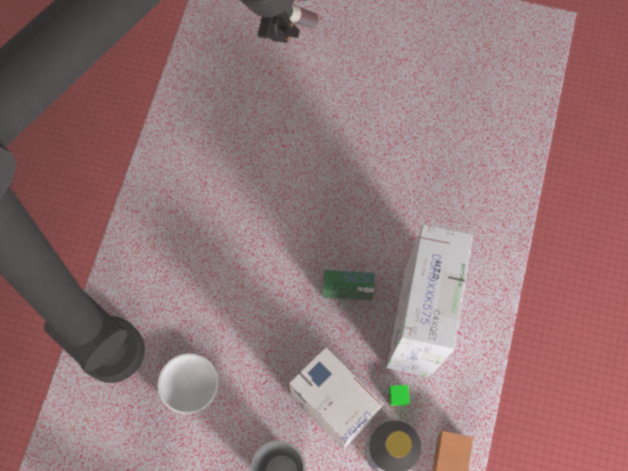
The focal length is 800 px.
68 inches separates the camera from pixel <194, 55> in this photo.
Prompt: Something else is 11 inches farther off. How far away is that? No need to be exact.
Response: 79 inches

